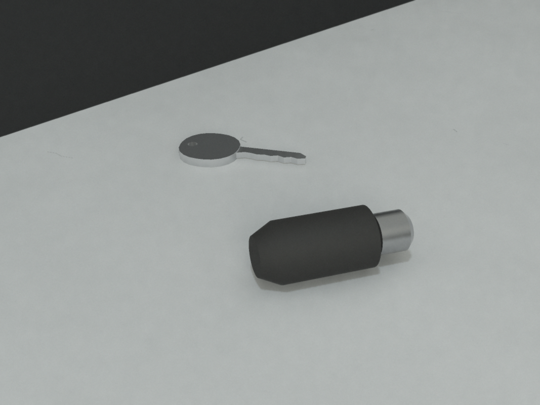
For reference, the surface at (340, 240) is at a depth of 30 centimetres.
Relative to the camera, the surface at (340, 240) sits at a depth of 30 centimetres.
